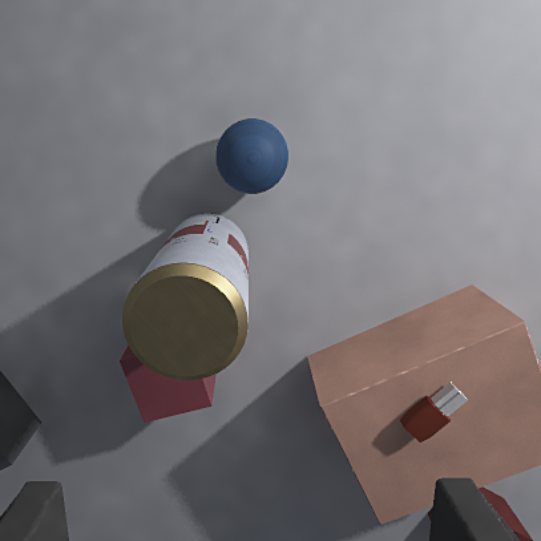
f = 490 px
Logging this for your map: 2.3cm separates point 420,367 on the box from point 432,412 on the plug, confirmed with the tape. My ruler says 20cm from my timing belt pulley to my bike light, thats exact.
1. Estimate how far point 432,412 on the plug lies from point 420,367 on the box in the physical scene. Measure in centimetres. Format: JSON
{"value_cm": 2.3}
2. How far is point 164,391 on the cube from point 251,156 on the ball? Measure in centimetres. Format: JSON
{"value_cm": 13.8}
